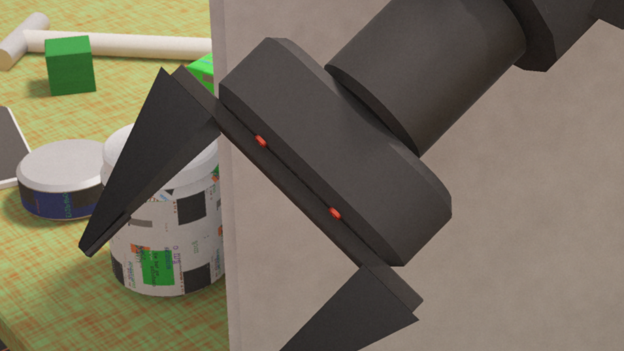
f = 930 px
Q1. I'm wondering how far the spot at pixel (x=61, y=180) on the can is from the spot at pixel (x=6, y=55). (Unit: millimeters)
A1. Approx. 320 millimeters

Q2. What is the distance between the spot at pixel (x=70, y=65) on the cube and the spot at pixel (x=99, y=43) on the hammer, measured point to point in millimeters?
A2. Approx. 93 millimeters

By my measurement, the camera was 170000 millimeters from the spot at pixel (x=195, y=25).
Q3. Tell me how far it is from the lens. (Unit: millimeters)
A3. 170000 millimeters can't be right. It looks like about 1119 millimeters.

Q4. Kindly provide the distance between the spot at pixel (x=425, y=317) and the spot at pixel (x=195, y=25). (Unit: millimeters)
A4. Approx. 678 millimeters

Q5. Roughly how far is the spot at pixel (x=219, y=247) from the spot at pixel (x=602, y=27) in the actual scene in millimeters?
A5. Approx. 326 millimeters

